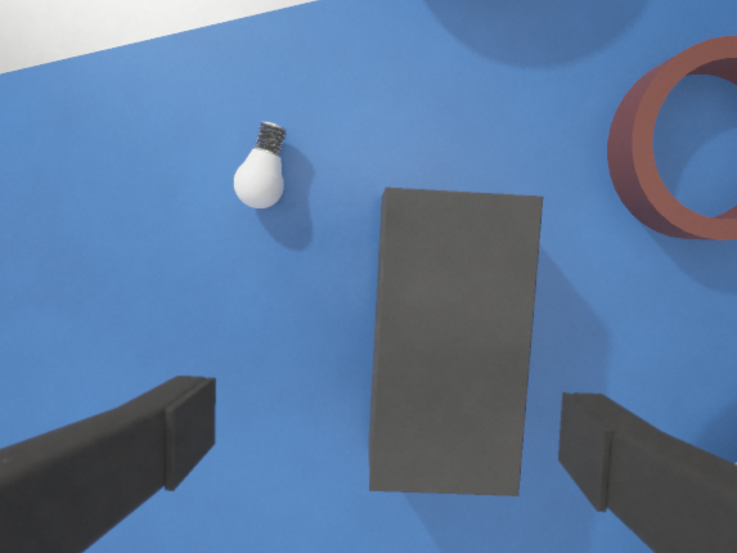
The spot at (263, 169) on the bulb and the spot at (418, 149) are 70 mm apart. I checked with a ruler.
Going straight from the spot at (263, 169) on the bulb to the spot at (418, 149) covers 70 mm.
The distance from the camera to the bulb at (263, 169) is 201 mm.
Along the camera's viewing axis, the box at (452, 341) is 179 mm out.
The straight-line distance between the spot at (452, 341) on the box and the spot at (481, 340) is 11 mm.
